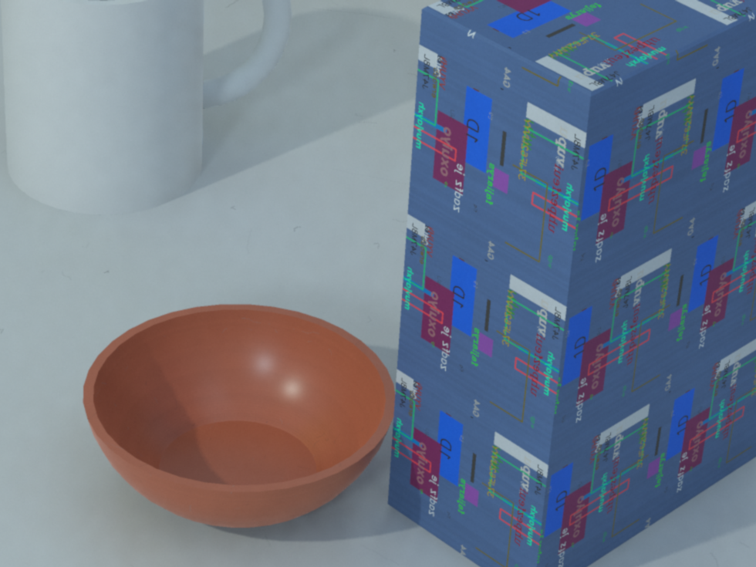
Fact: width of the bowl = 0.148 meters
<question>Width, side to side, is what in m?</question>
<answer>0.148</answer>
